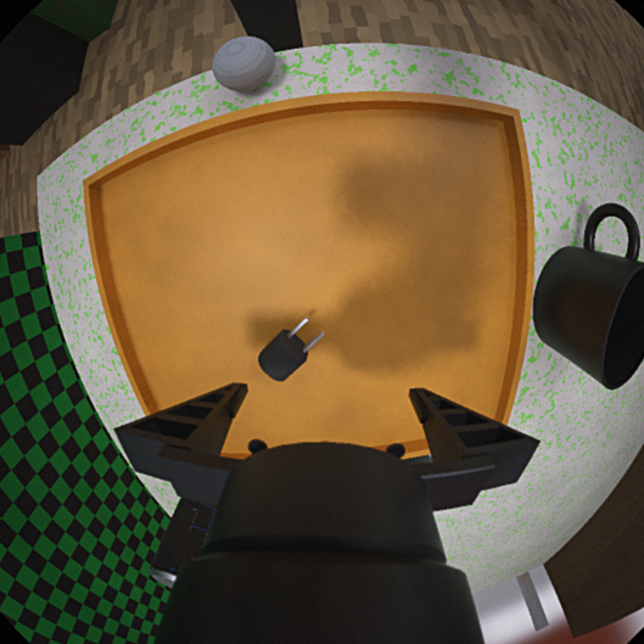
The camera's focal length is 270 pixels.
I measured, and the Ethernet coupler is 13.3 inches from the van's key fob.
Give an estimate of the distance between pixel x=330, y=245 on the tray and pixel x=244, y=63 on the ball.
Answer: Roughly 4.7 inches
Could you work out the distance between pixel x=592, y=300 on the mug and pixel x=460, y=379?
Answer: Roughly 4.4 inches
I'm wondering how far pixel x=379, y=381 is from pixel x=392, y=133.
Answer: Roughly 6.4 inches
